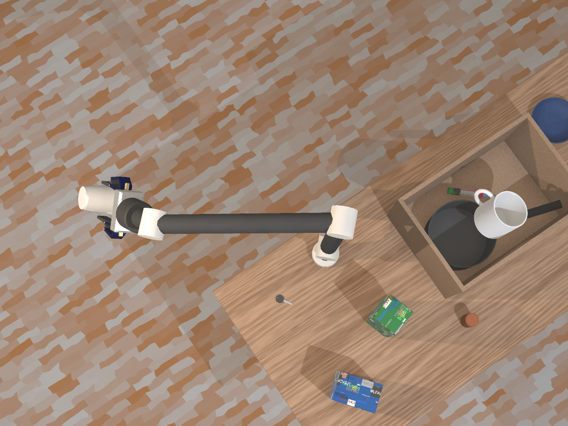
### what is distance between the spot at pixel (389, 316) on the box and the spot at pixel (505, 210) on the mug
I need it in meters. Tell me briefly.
0.41 m

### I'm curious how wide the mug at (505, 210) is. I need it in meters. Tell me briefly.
About 0.12 m across.

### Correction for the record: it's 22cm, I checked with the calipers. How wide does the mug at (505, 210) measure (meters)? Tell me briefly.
0.22 m

